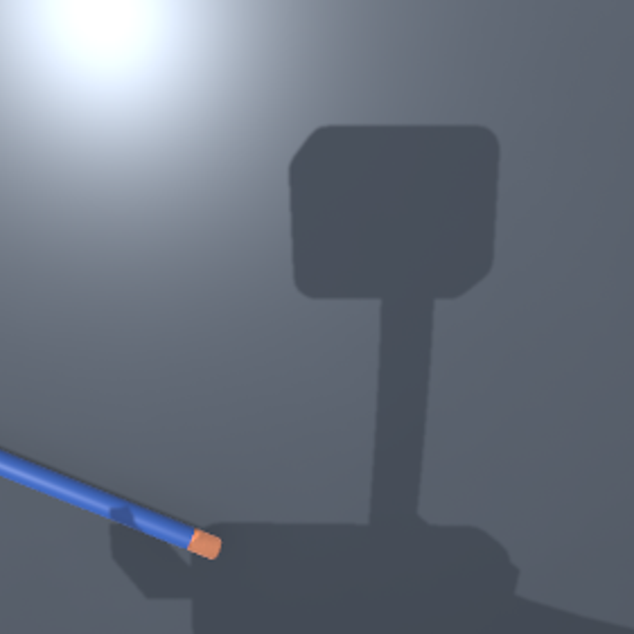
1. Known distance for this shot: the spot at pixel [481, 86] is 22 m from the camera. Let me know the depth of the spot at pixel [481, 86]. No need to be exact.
22 m can't be right. It looks like about 22 cm.
